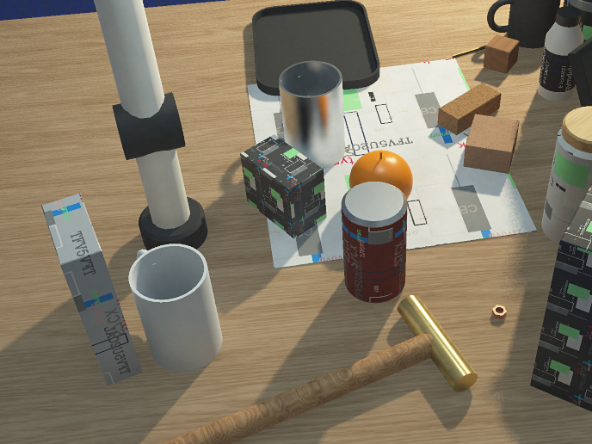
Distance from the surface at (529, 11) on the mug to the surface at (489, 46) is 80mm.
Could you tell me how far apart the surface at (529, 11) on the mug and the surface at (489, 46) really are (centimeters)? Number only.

8

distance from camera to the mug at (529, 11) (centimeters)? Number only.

116.7

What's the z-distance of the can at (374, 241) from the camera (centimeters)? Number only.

81.9

